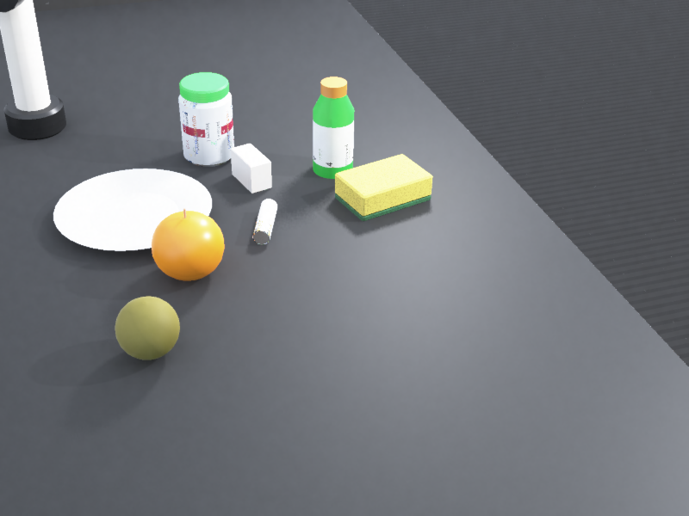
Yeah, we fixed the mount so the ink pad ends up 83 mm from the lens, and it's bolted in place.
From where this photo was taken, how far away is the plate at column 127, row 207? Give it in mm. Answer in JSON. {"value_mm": 1043}
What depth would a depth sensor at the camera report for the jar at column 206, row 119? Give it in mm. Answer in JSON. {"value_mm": 1087}
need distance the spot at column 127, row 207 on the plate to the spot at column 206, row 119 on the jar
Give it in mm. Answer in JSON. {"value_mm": 141}
